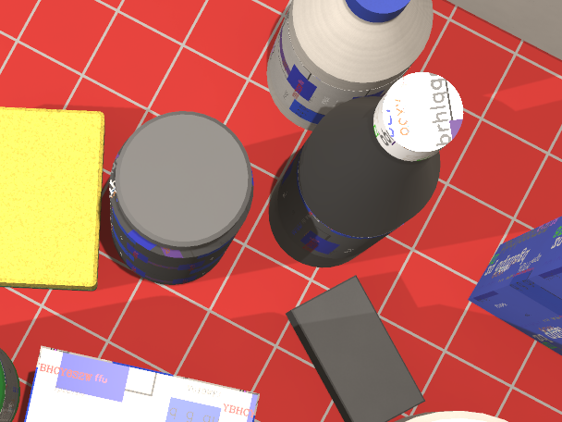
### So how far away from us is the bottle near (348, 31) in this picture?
22.9 inches

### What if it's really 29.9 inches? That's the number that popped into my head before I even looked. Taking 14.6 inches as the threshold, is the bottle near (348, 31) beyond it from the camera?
yes

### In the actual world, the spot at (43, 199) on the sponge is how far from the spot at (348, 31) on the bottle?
7.3 inches

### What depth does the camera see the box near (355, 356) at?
26.6 inches

